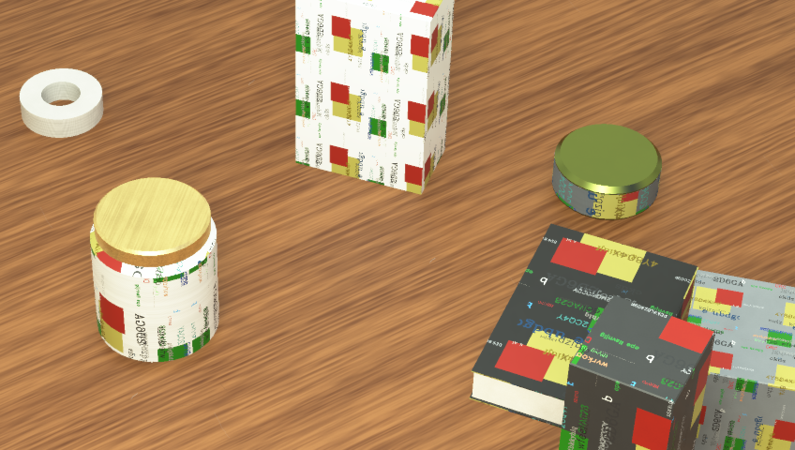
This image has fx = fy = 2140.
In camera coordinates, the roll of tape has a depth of 1.72 m.
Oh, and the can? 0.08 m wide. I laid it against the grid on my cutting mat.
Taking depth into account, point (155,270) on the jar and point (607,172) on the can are 0.37 m apart.
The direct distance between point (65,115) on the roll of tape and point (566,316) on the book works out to 0.43 m.
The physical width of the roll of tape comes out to 0.06 m.
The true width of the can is 0.08 m.
